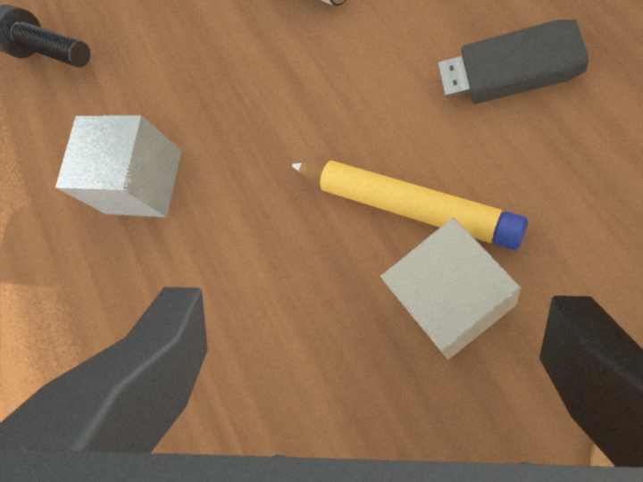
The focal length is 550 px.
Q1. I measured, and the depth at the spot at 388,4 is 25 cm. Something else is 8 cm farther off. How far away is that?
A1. 33 cm

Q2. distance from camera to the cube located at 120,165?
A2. About 22.3 cm

